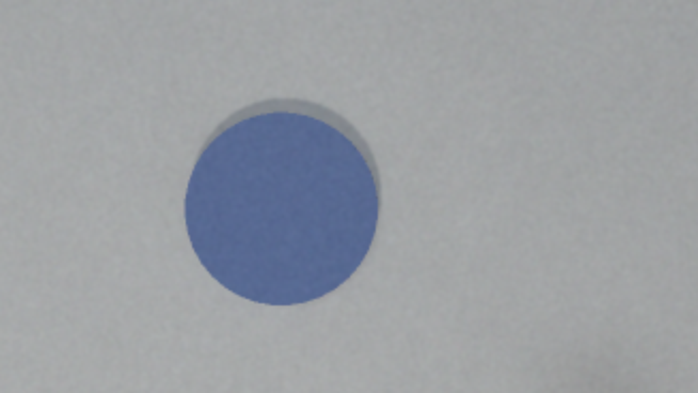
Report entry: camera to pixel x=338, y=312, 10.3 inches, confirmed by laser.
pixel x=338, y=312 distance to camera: 10.3 inches
